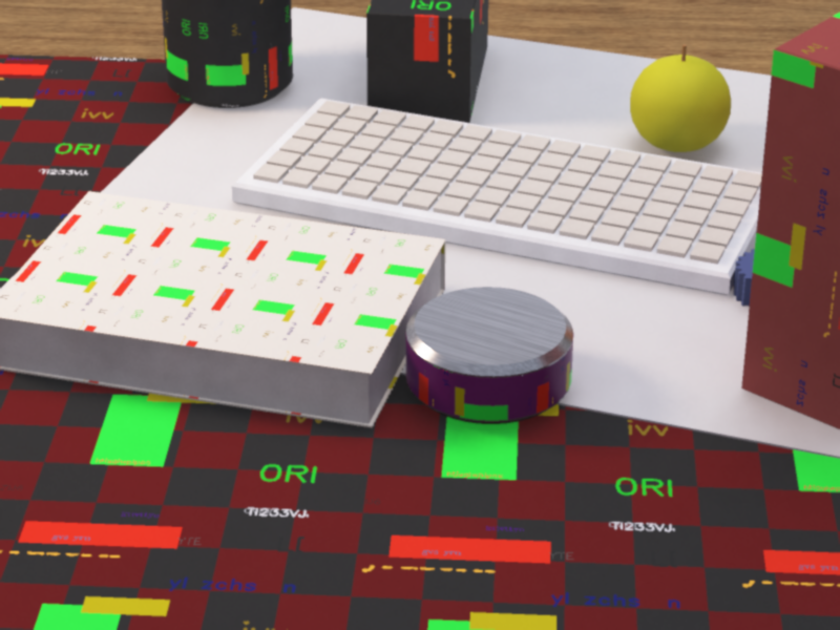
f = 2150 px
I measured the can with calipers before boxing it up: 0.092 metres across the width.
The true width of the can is 0.092 metres.
